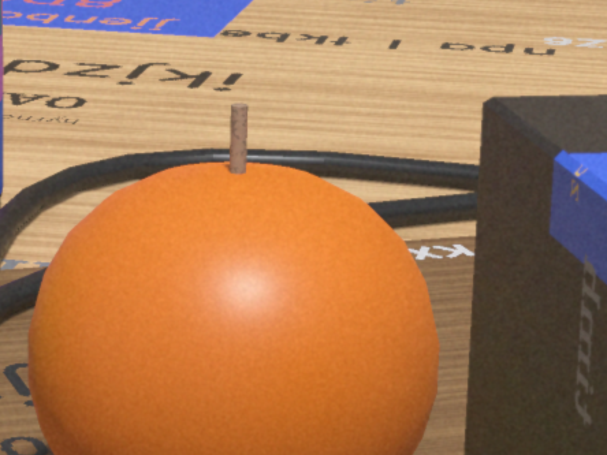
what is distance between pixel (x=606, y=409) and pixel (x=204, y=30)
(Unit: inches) 22.3 inches.
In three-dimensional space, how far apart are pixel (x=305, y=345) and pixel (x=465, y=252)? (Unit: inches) 7.7 inches.
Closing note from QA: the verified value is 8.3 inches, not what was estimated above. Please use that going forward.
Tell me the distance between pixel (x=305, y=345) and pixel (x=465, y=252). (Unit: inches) 8.3 inches.
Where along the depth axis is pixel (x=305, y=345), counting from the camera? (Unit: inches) 14.4 inches.
